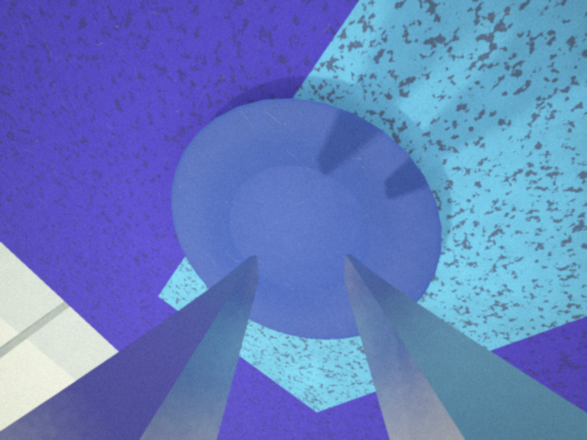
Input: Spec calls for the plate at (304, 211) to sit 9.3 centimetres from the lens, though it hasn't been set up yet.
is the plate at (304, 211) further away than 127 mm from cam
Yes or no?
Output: yes
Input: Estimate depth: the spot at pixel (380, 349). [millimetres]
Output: 80 mm
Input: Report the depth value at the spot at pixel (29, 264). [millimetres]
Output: 372 mm
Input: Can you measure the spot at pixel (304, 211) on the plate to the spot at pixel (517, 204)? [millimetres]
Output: 142 mm
